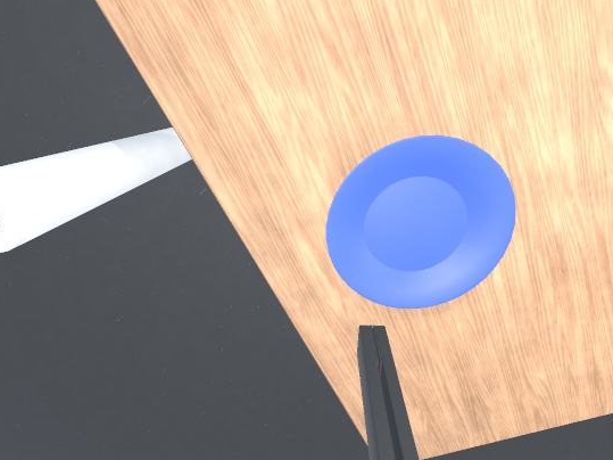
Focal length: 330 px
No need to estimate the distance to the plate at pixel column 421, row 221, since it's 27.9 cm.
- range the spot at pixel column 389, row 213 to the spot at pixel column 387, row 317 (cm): 11
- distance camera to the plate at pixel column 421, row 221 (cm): 27.9
